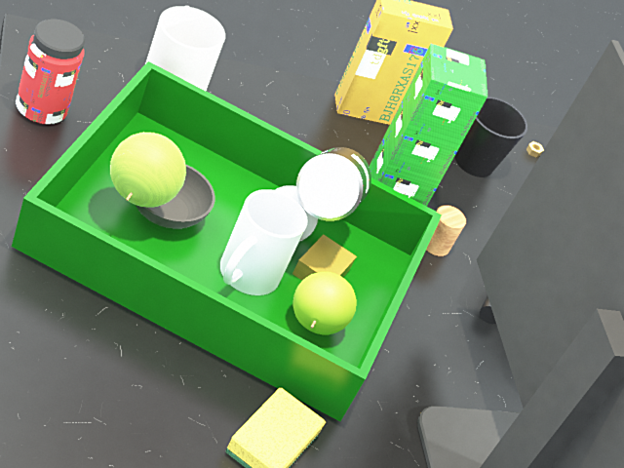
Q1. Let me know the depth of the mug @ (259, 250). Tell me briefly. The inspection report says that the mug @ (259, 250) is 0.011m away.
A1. I think there's been a mix-up: it looks like 1.42m, not 0.011m.

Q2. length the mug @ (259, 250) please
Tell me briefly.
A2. My estimate is 0.12m.

